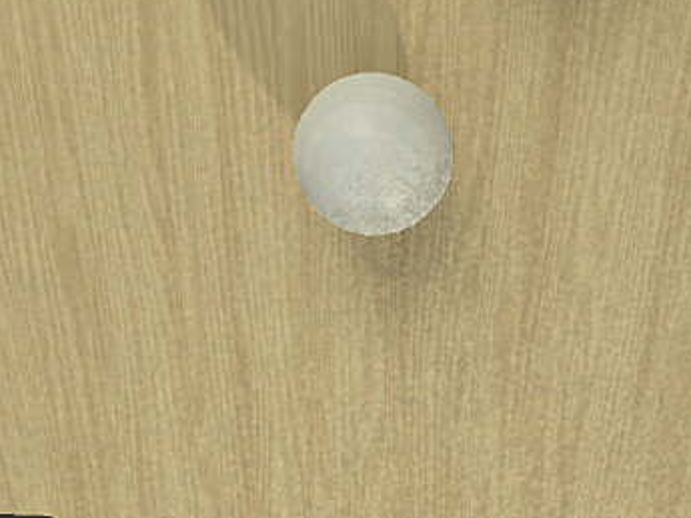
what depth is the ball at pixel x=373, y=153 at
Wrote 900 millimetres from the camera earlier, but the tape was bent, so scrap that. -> 259 millimetres
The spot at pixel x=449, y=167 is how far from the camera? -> 278 millimetres
